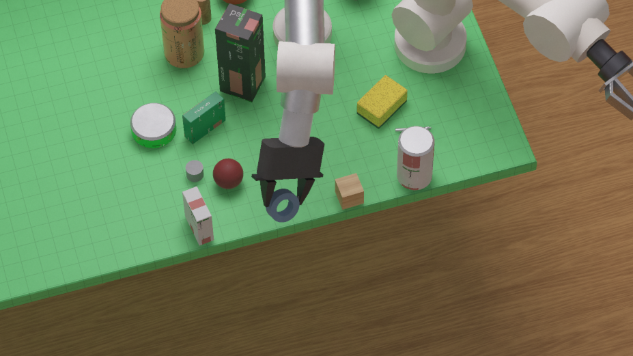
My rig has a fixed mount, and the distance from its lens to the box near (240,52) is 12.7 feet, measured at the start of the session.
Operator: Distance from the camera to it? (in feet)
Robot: 12.7
